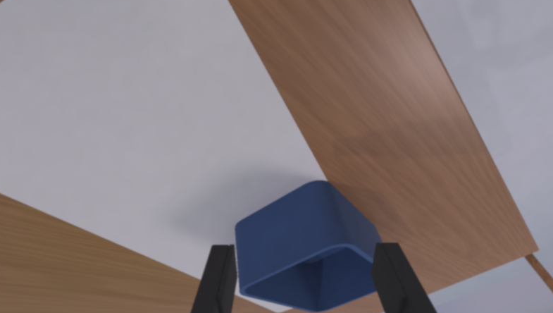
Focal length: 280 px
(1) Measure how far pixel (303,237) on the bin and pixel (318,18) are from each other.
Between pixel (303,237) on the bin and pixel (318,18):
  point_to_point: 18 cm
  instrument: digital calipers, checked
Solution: 18 cm
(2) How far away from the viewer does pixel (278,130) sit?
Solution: 22.8 cm
